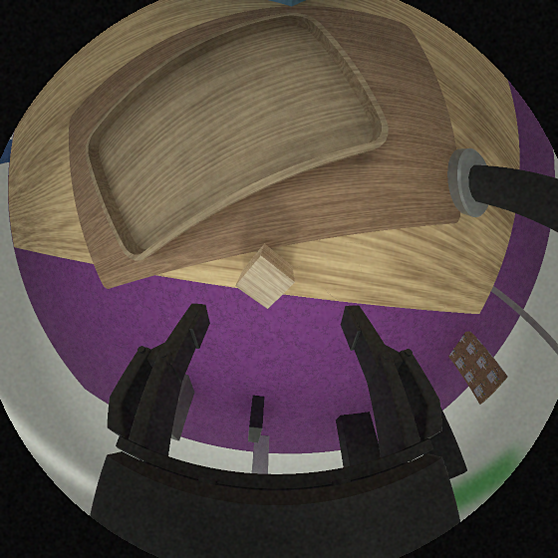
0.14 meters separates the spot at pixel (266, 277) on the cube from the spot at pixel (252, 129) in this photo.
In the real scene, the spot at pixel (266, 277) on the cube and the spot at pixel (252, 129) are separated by 0.14 meters, point to point.
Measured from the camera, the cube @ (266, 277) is 0.163 meters away.
